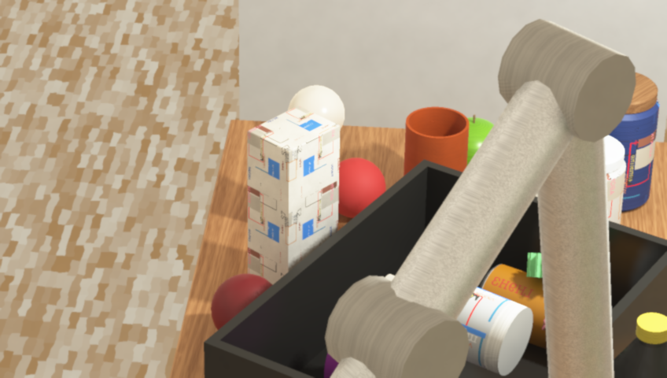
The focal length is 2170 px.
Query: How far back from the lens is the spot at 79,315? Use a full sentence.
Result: The z-distance from the camera to the spot at 79,315 is 3.67 metres.
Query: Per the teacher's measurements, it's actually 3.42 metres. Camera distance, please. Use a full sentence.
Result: The spot at 79,315 sits 3.42 metres from the camera.
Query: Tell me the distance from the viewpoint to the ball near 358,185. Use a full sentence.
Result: The ball near 358,185 is at a depth of 2.21 metres.
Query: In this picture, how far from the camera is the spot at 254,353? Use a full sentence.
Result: In camera coordinates, the spot at 254,353 has a depth of 1.92 metres.
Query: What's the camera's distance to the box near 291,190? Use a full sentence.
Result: The box near 291,190 sits 2.02 metres from the camera.
